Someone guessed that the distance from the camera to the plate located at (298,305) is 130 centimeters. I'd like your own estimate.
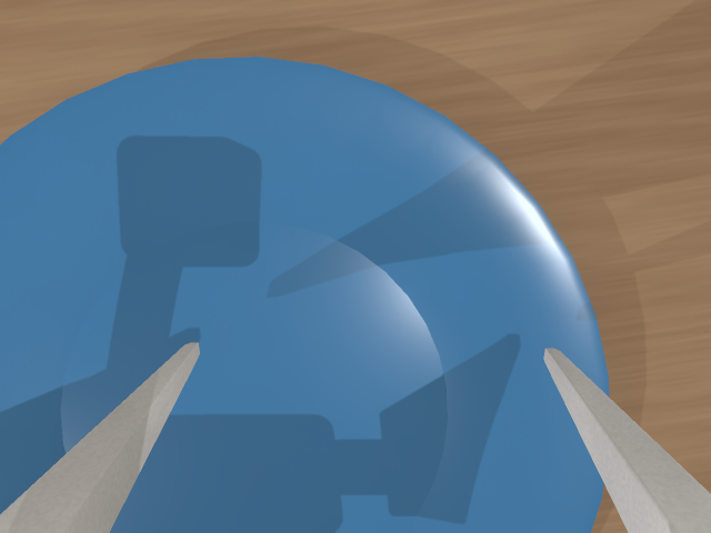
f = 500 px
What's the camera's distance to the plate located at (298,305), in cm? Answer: 15 centimeters
